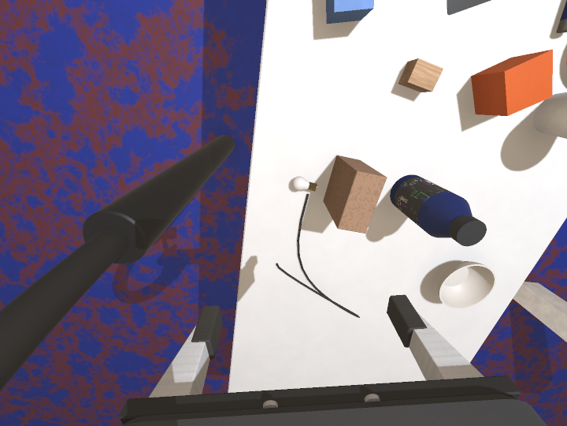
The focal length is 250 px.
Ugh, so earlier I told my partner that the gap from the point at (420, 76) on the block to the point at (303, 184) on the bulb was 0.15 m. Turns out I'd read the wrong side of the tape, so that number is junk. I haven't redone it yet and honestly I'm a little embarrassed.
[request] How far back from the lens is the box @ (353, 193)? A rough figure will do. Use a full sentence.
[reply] The box @ (353, 193) is at a depth of 0.27 m.
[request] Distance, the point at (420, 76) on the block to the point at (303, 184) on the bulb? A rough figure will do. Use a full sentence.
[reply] The point at (420, 76) on the block and the point at (303, 184) on the bulb are 0.19 m apart.
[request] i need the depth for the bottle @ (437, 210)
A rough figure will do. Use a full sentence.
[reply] Along the camera's viewing axis, the bottle @ (437, 210) is 0.28 m out.
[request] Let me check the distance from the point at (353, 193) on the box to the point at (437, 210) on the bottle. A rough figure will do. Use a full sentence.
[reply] Going straight from the point at (353, 193) on the box to the point at (437, 210) on the bottle covers 0.1 m.
